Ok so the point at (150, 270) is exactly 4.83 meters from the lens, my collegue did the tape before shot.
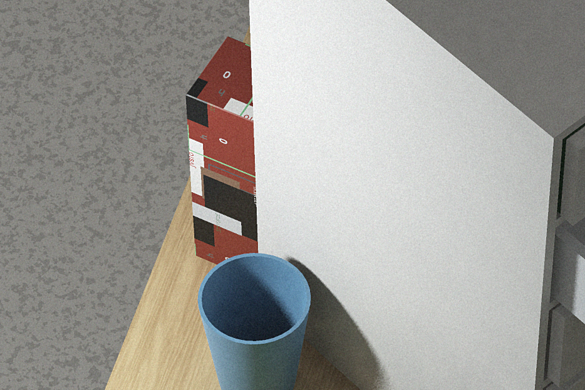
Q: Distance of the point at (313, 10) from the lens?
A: approximately 2.97 meters
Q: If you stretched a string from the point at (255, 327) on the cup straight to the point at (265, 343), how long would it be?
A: approximately 0.14 meters
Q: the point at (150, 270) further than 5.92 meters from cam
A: no
